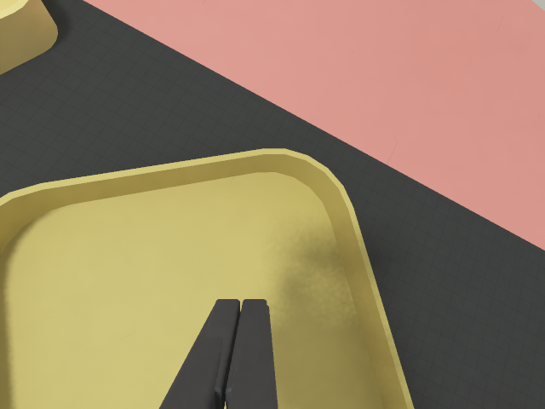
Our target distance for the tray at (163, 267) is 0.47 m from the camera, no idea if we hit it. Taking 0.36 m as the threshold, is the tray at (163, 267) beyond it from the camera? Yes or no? No
